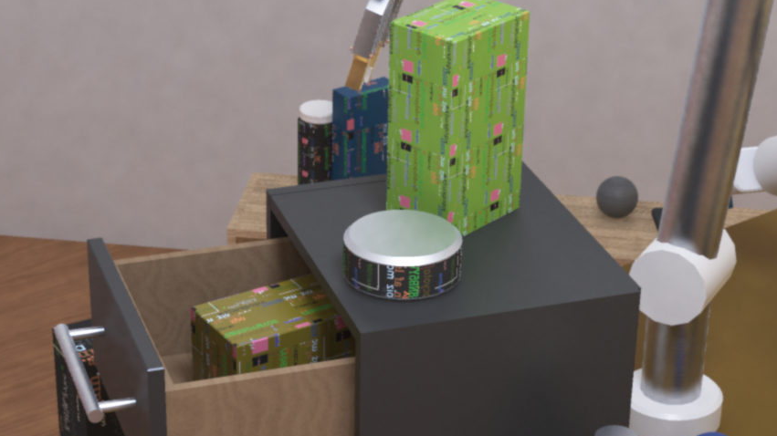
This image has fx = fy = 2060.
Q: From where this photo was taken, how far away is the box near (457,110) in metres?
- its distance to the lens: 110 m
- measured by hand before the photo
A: About 1.48 m, going by the photo. Is 110 m a typo?
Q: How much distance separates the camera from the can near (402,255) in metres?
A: 1.44 m
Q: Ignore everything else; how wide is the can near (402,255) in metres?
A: 0.08 m
